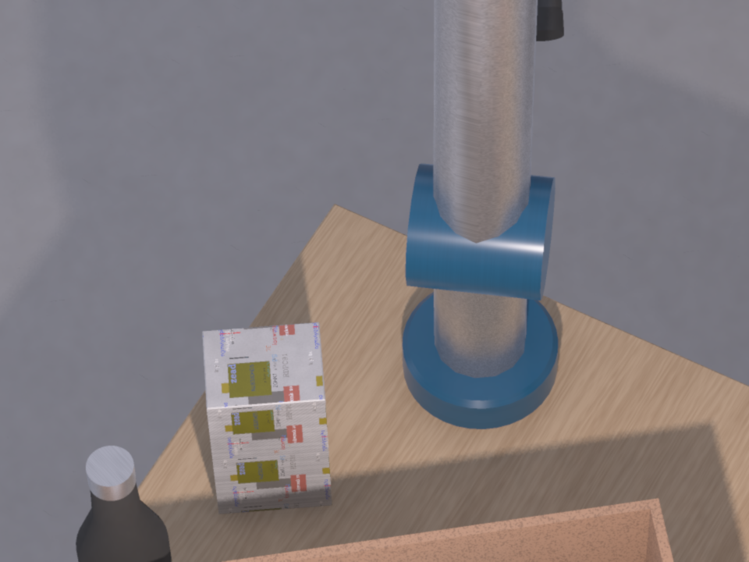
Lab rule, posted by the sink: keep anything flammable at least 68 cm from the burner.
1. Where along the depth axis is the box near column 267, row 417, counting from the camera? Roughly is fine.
About 228 cm.
